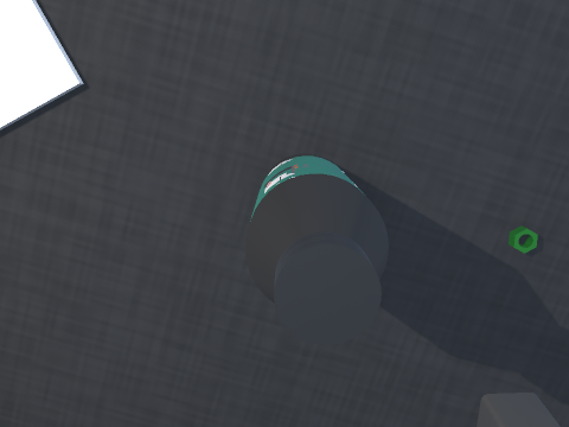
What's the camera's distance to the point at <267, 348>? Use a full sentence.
Along the camera's viewing axis, the point at <267, 348> is 287 mm out.
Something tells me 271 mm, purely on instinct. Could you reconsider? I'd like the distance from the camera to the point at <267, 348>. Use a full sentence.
The distance from the camera to the point at <267, 348> is 287 mm.
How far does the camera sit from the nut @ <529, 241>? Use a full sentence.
The nut @ <529, 241> is at a depth of 268 mm.
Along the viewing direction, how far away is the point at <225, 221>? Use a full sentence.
The distance between the lens and the point at <225, 221> is 269 mm.
